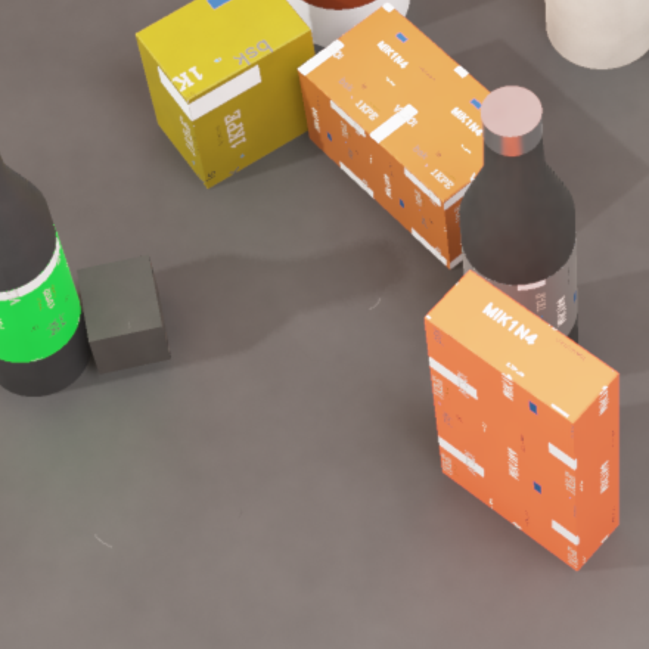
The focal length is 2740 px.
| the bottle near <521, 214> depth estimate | 4.5ft |
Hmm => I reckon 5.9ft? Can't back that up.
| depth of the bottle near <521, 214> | 4.5ft |
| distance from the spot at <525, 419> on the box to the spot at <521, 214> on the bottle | 0.3ft |
